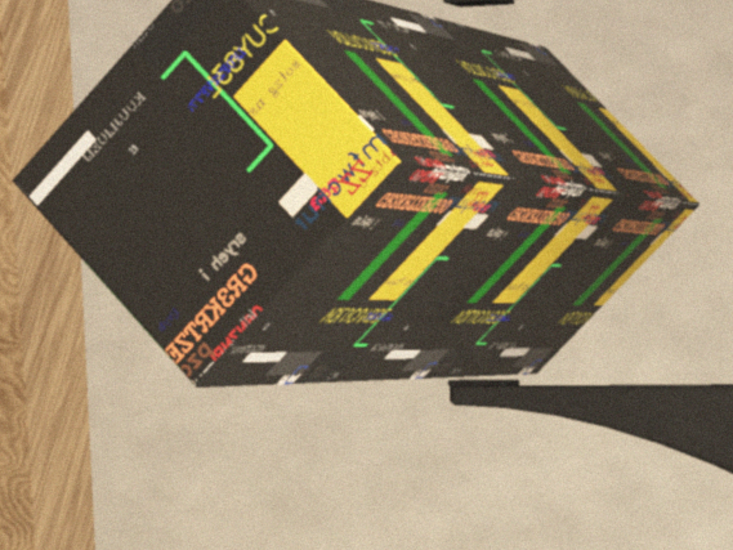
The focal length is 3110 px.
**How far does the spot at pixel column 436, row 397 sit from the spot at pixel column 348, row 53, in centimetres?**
161.9

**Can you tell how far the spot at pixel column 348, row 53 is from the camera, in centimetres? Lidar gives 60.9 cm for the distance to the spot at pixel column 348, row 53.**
60.9

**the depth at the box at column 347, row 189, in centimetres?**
57.6

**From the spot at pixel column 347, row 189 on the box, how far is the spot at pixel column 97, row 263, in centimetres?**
5.3

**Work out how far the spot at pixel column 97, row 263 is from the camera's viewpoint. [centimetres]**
59.4

